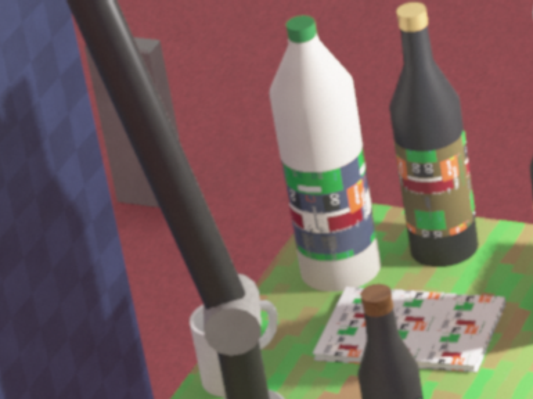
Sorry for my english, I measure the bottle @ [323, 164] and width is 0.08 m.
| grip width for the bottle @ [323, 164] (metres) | 0.08 |
